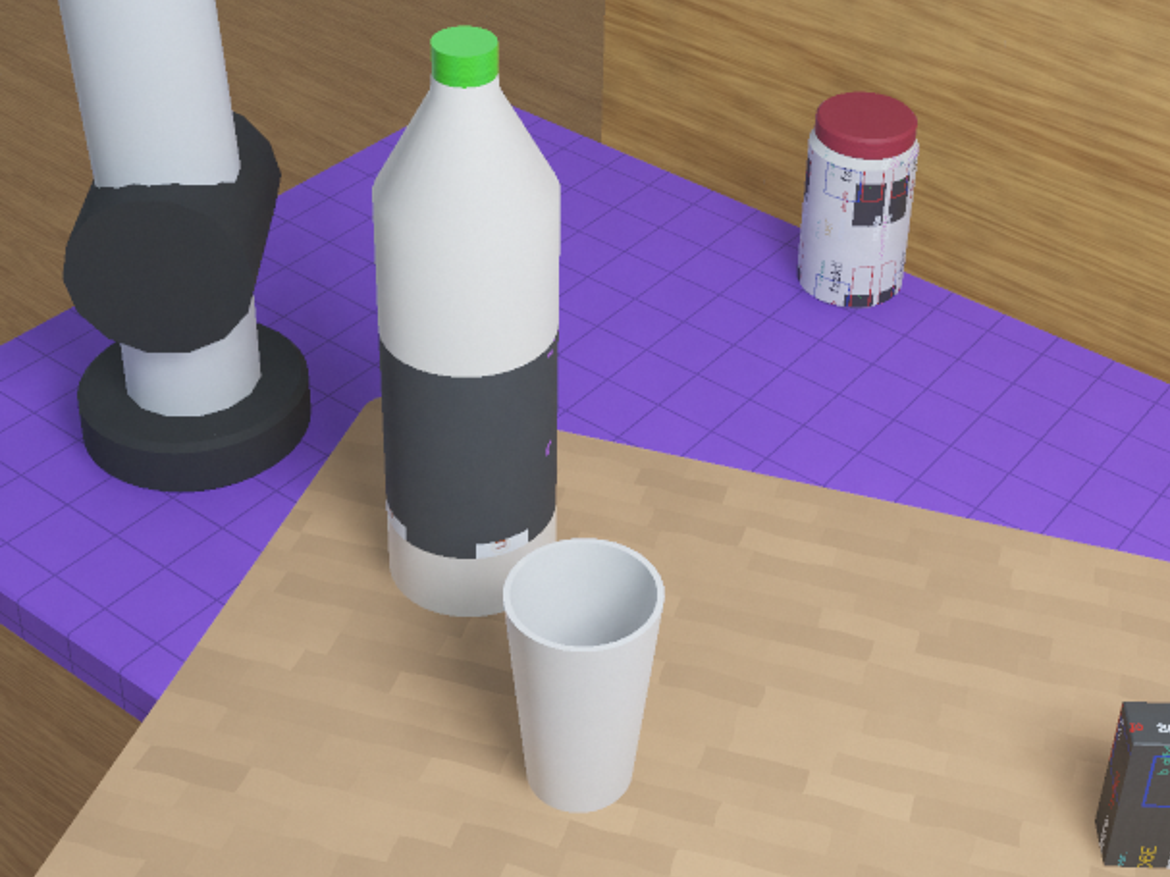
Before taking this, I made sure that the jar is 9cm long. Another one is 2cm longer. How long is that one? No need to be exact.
11cm.
